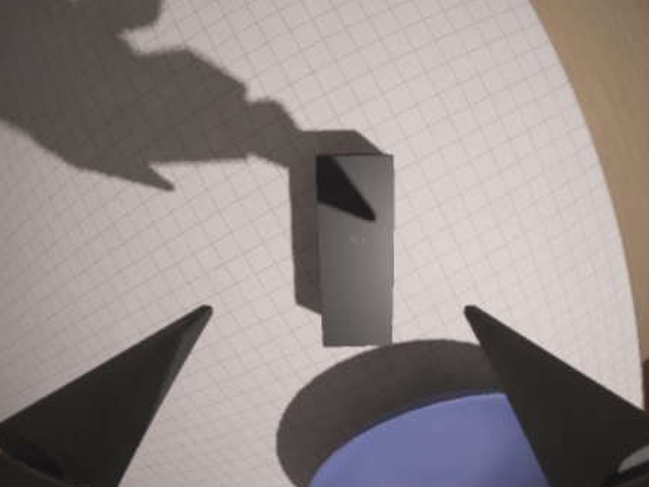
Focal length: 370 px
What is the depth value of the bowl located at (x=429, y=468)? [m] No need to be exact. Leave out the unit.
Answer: 0.24
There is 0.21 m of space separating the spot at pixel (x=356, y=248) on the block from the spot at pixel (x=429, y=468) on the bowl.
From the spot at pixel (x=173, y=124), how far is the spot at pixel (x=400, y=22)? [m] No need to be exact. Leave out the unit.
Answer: 0.15
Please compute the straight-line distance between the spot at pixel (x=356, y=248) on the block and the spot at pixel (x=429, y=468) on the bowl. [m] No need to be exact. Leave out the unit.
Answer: 0.21
